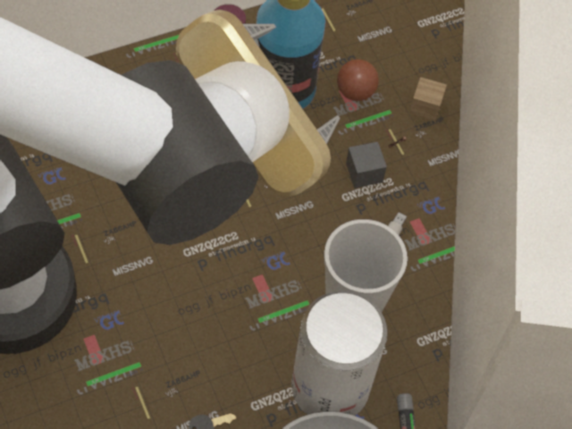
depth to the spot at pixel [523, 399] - 92.1 cm
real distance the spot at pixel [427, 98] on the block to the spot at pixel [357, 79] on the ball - 6.9 cm
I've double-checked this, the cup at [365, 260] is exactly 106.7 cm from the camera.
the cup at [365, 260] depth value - 106.7 cm
